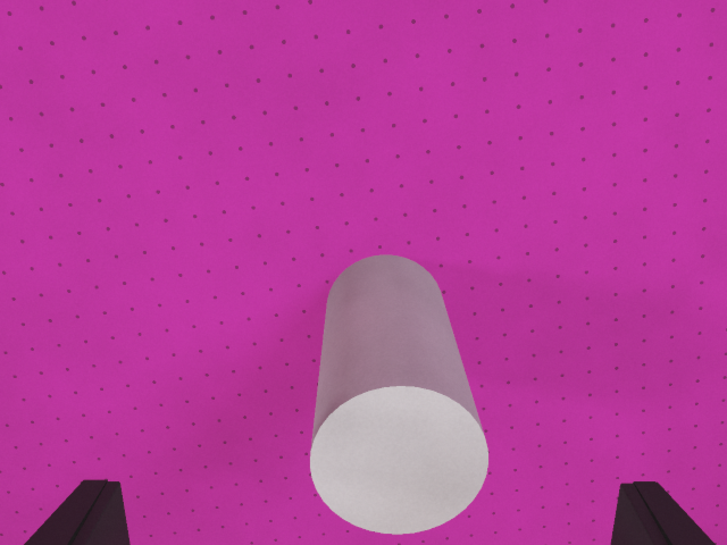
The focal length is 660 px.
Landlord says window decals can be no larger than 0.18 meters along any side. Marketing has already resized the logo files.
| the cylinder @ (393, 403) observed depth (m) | 0.147 |
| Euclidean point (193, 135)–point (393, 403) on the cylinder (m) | 0.115 |
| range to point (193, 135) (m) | 0.212 |
